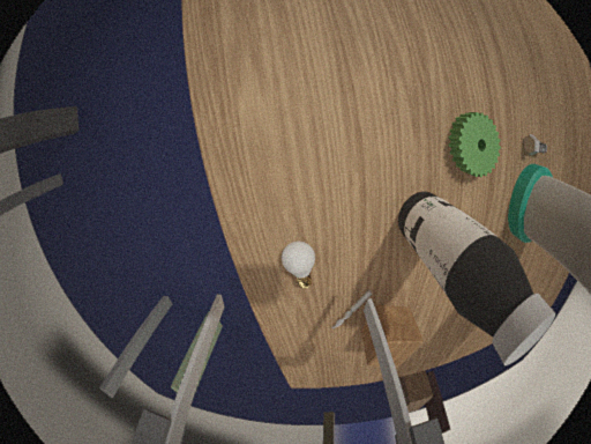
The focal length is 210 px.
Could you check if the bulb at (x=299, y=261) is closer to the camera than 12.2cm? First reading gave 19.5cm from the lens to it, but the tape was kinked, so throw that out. no
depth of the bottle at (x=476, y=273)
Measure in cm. 6.5cm
